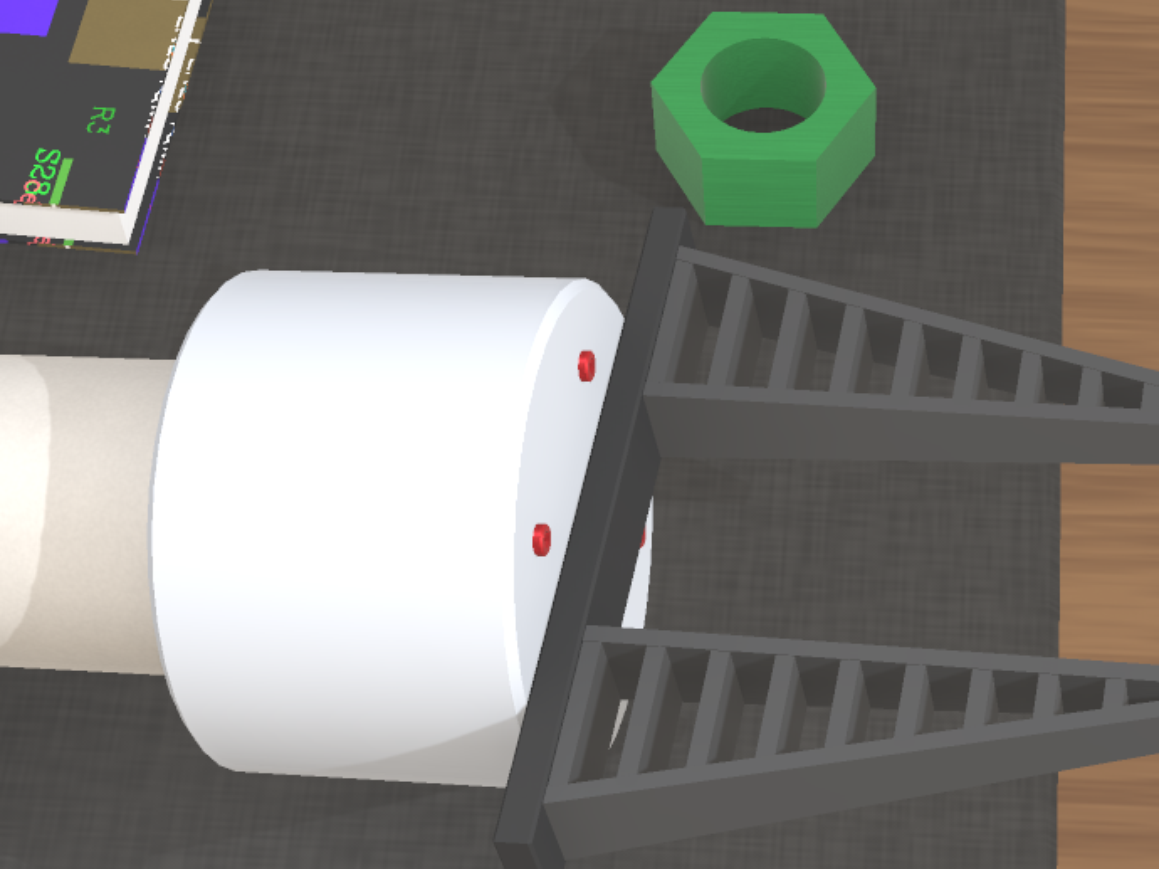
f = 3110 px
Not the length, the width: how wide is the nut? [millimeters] 44mm
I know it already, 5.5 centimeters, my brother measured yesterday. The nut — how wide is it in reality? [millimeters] 55mm
